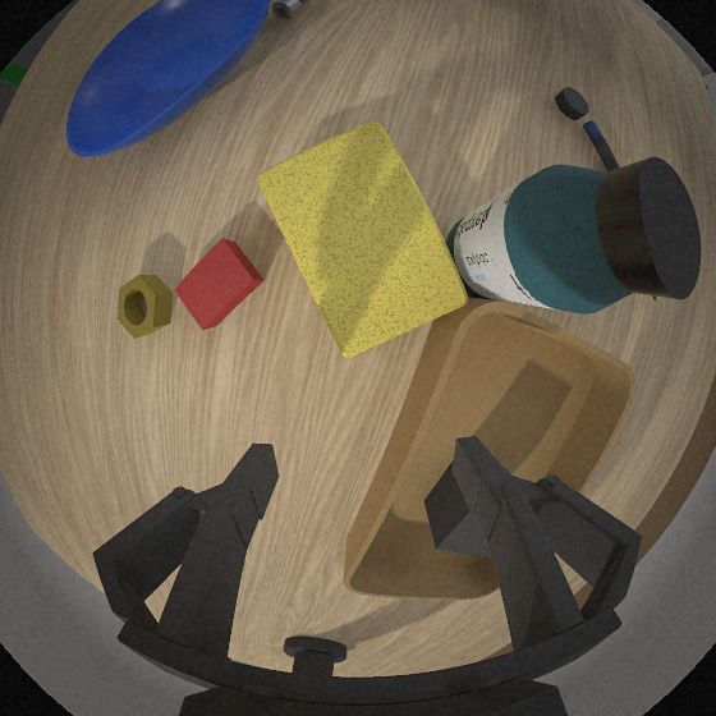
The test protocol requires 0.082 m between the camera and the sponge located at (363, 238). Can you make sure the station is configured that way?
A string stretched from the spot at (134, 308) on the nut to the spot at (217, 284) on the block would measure 0.069 m.
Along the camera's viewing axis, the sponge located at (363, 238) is 0.103 m out.
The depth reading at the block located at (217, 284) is 0.123 m.
